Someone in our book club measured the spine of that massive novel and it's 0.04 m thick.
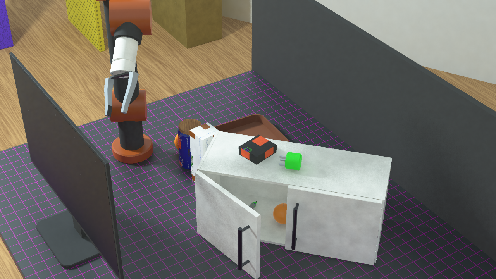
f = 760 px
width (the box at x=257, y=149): 0.09 m
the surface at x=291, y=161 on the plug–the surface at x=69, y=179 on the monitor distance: 0.59 m
